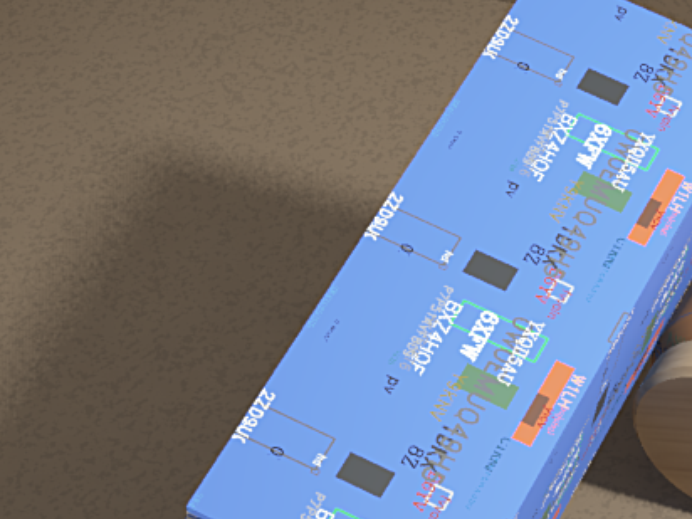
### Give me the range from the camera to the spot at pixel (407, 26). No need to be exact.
approximately 97 cm

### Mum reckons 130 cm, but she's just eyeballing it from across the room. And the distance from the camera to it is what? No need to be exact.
approximately 97 cm

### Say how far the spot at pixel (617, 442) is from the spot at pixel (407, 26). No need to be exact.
approximately 22 cm

